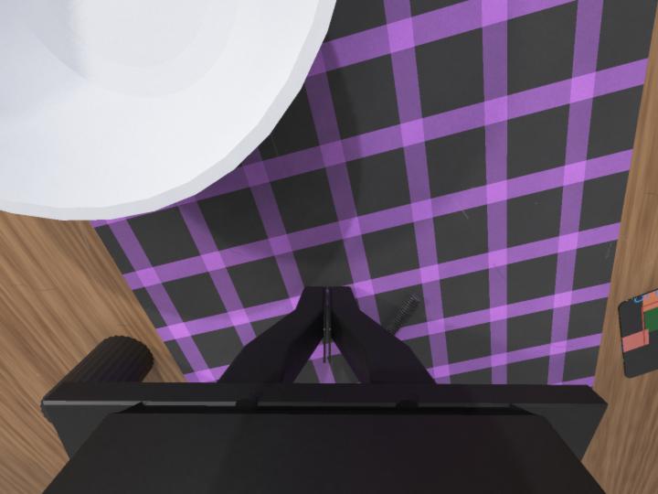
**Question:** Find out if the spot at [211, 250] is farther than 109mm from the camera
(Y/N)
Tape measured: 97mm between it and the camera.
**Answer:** N

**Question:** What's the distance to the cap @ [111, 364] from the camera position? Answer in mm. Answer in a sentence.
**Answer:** Relative to the camera, the cap @ [111, 364] sits at a depth of 99mm.

